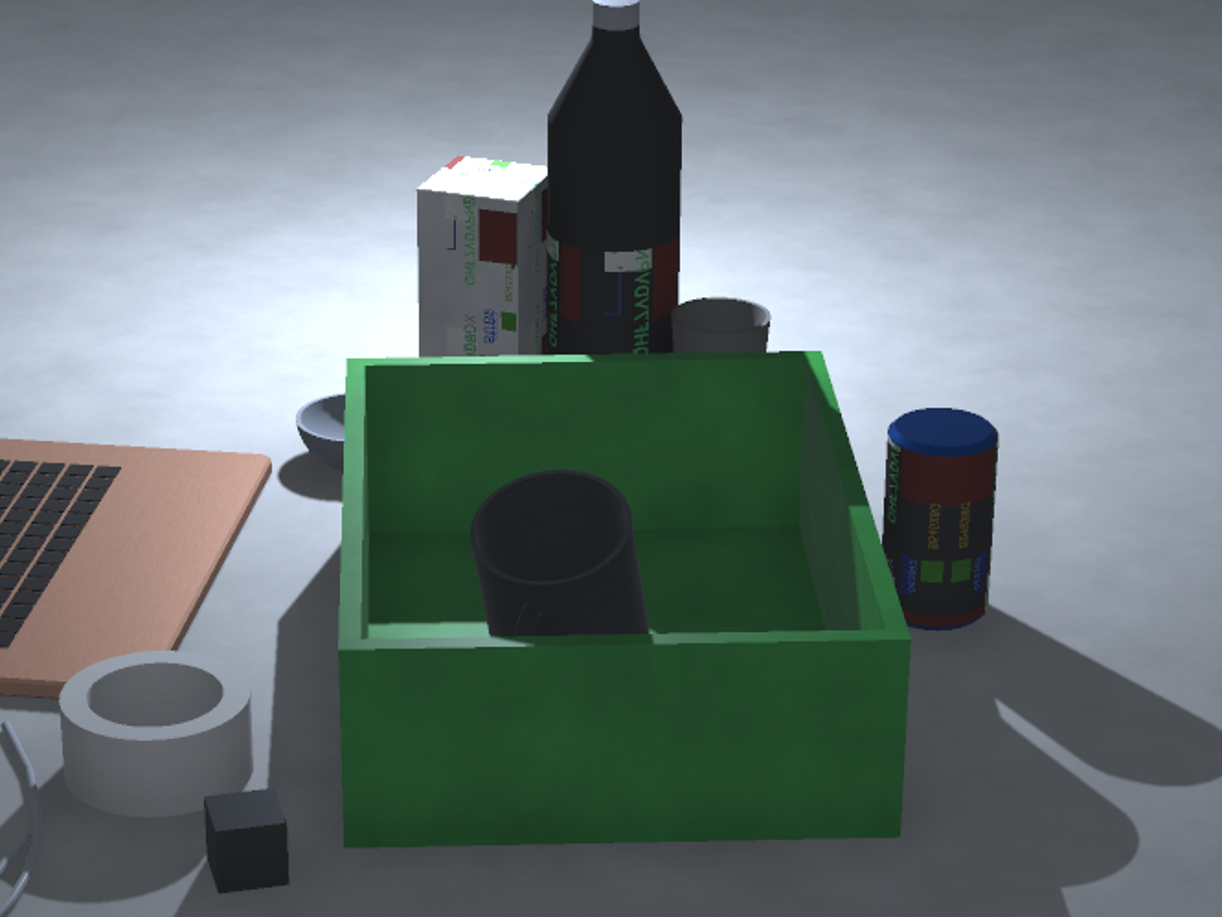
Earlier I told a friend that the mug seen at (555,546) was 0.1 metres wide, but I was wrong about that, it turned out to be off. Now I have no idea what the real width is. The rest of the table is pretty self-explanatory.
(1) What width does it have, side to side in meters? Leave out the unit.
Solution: 0.09
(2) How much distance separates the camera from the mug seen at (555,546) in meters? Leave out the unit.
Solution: 1.88
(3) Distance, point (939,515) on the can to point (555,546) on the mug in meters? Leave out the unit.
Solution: 0.26
